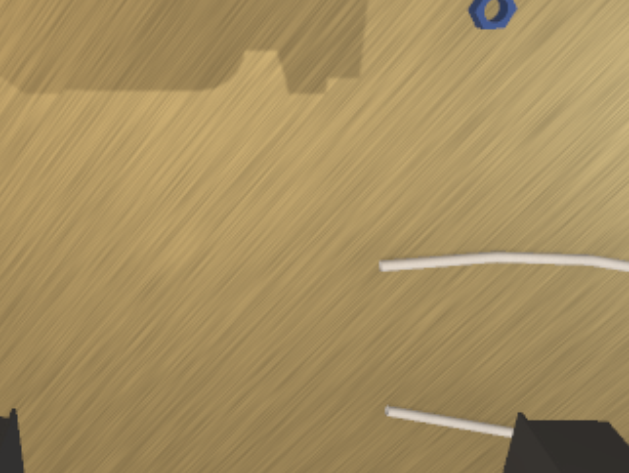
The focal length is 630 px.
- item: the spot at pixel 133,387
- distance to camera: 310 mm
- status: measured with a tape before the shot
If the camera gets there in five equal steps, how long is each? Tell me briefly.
That would be 62 mm.
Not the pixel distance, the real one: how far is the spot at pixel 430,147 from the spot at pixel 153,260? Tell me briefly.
134 mm
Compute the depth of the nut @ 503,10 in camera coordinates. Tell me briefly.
The camera is 265 mm from the nut @ 503,10.
